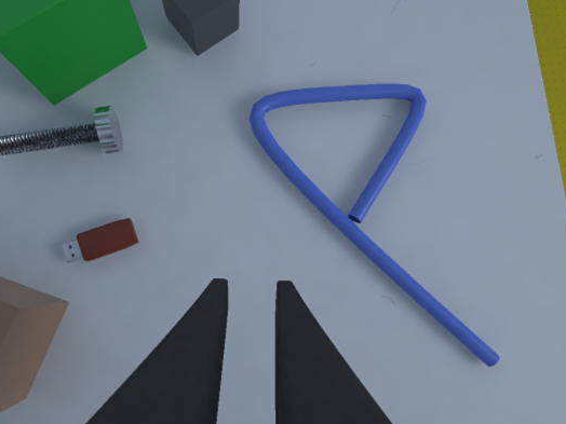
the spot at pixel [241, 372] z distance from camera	16.6cm
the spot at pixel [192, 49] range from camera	18.6cm
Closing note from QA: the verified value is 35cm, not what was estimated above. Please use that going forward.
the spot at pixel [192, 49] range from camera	35cm
